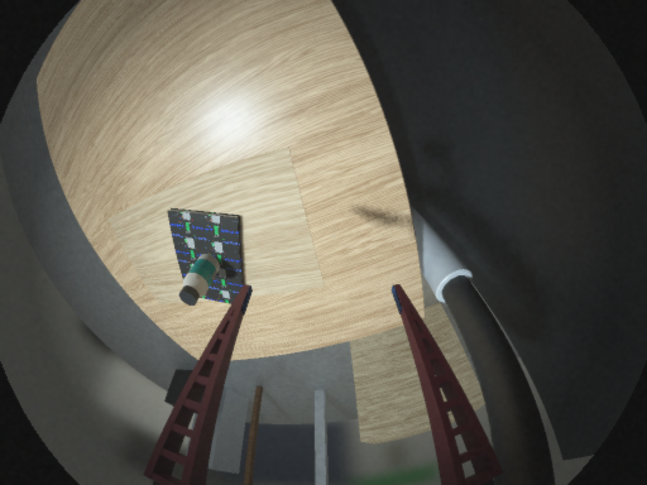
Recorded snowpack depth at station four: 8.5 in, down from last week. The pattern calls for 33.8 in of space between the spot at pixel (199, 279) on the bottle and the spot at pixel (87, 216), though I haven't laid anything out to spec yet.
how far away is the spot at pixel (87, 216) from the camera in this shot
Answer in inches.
Depth: 11.2 in.

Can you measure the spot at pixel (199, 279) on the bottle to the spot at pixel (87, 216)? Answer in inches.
About 15.6 in.

